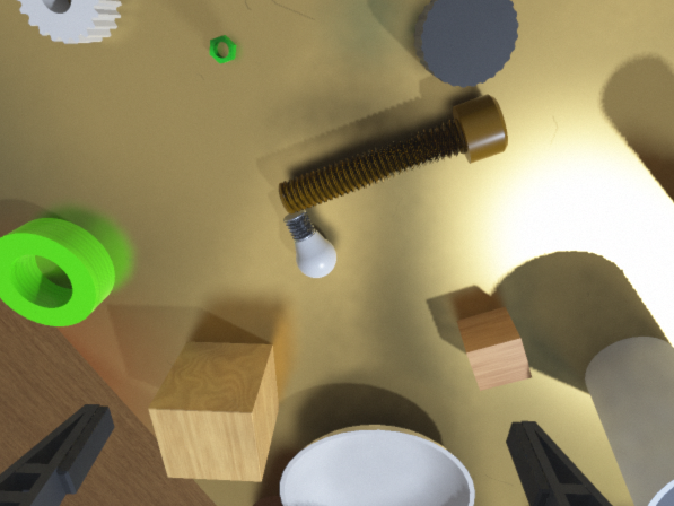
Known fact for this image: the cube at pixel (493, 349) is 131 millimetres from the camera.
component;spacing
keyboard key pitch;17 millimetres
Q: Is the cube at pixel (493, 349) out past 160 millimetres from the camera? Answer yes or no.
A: No.
